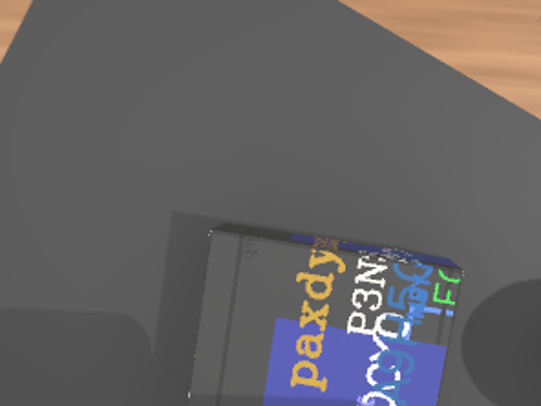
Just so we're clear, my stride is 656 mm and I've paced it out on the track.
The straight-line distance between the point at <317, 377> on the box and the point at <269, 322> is 19 mm.
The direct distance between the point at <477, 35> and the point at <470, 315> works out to 81 mm.
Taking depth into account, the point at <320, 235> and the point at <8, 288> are 100 mm apart.
